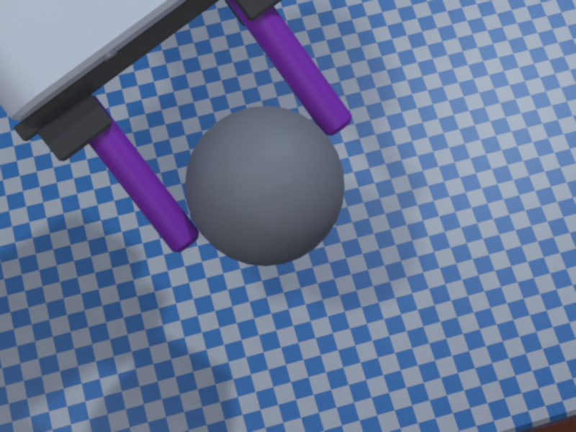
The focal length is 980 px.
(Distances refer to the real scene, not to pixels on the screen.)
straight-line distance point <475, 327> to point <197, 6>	20.7 cm.
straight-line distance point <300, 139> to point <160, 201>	5.3 cm.
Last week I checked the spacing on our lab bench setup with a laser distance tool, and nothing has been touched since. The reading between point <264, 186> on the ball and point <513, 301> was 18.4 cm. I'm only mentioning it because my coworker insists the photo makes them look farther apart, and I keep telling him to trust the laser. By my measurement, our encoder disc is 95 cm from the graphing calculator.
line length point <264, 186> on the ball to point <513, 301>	18.4 cm.
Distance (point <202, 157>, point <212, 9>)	19.8 cm.
